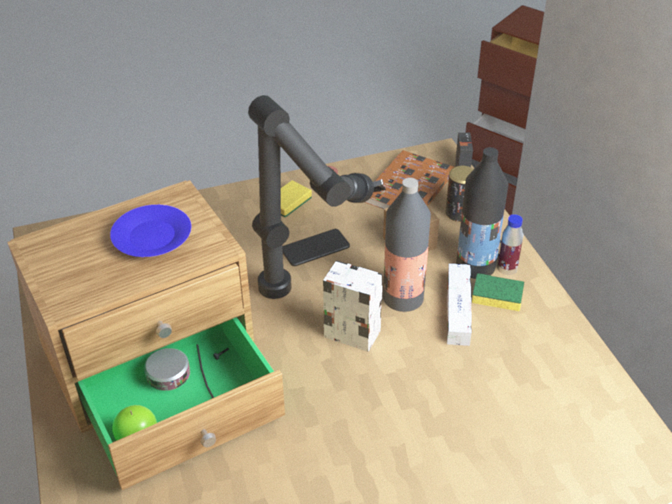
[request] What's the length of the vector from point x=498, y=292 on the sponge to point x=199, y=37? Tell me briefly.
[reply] I get 3.19 metres.
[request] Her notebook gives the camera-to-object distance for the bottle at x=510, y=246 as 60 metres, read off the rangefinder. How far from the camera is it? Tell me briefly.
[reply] 60 metres can't be right. It looks like about 1.93 metres.
